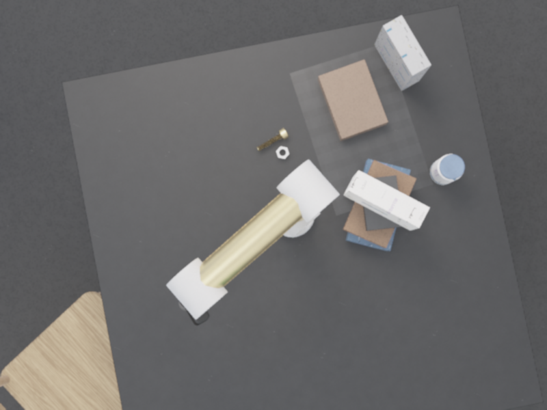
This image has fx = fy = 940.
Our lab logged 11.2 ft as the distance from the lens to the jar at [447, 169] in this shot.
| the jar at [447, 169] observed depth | 11.2 ft |
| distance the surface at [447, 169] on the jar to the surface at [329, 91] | 1.8 ft |
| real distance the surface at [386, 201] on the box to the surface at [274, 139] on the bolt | 1.9 ft |
